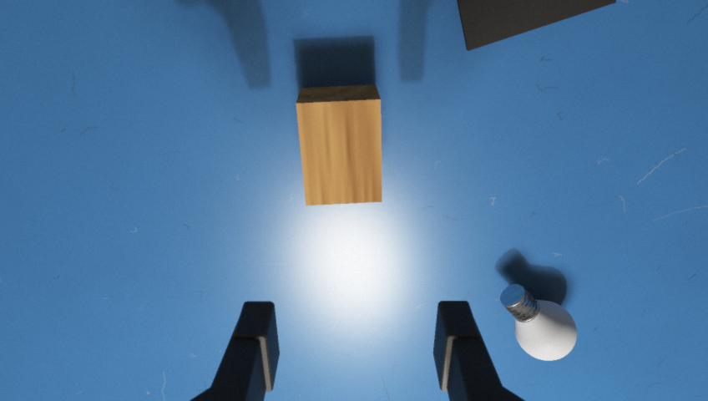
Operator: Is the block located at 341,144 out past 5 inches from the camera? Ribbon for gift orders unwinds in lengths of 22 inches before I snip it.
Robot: Yes
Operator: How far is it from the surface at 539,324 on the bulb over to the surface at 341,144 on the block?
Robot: 5 inches
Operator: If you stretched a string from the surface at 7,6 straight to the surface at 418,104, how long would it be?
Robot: 7 inches
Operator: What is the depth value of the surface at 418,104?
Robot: 8 inches
